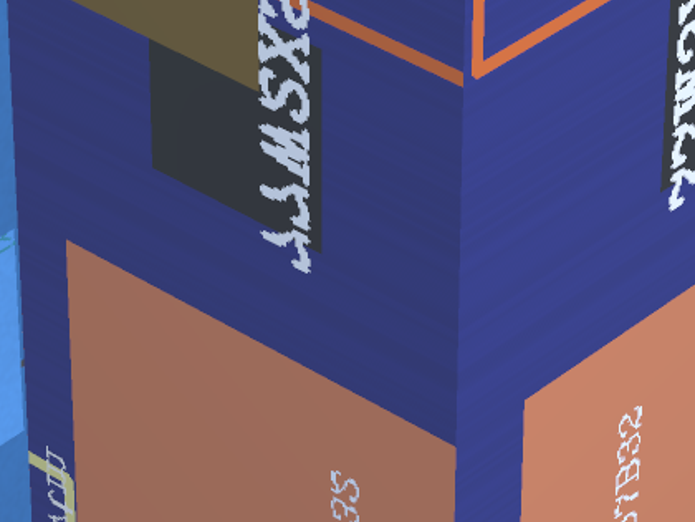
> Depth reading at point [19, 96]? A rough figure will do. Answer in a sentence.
It's roughly 0.47 m from the lens.
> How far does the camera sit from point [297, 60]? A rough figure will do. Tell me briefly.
Approximately 0.43 m.
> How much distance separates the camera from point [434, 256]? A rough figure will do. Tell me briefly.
About 0.43 m.
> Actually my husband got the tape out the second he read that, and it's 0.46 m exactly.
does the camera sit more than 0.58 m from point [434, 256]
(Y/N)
N
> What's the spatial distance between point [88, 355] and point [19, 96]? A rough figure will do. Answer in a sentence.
It comes to 0.03 m.
